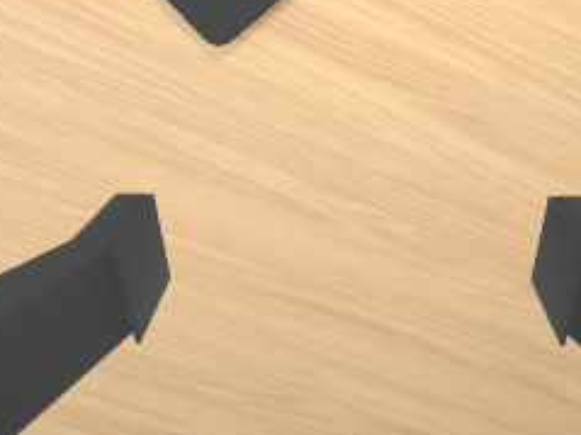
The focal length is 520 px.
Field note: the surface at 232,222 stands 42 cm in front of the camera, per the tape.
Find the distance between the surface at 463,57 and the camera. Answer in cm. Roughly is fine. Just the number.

32

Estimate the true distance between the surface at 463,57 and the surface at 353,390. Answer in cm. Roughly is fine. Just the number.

35

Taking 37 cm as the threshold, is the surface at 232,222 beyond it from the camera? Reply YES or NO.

YES.

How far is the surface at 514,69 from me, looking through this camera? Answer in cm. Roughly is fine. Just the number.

32

